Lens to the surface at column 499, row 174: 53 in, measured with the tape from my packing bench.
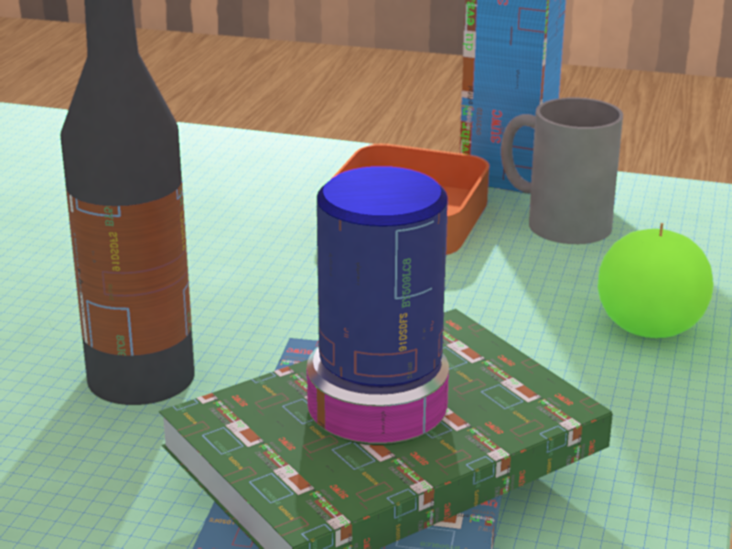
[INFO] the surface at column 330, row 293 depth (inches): 33
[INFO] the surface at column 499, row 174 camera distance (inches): 53
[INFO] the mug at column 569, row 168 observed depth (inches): 48
